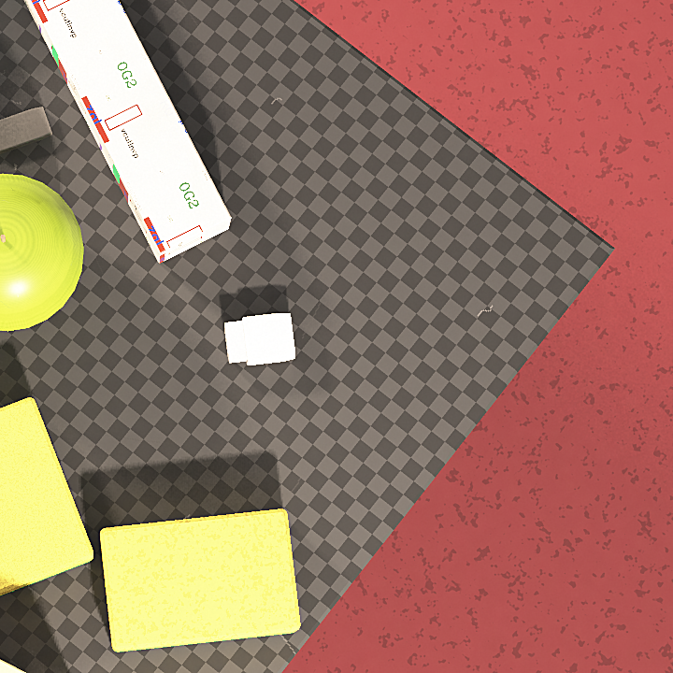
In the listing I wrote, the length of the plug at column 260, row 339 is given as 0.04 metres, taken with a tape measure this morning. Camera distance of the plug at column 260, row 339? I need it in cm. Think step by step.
Physical size ≈ 4.0 cm (from the question)
Opposite edges: (226, 343), (293, 335)
Size in the image = √((293 - 226)² + (343 - 335)²) = 67 px
Focal length ≈ 3150 px
Depth = focal length · physical size / size in the image = 3150 · 4.0 / 67 = 188.1 cm
